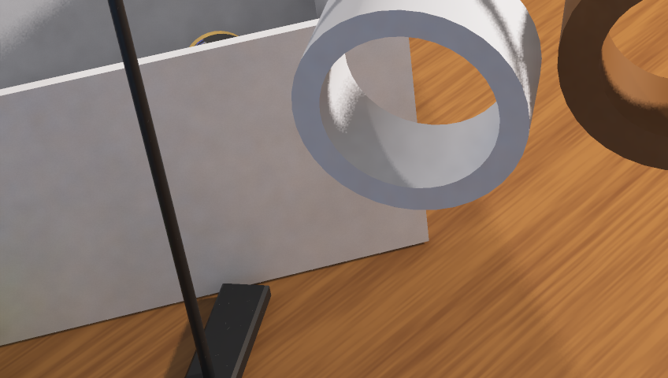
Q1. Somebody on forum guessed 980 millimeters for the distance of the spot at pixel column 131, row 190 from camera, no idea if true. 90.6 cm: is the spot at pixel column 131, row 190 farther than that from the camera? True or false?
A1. false

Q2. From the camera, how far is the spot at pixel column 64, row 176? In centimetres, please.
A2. 73.8

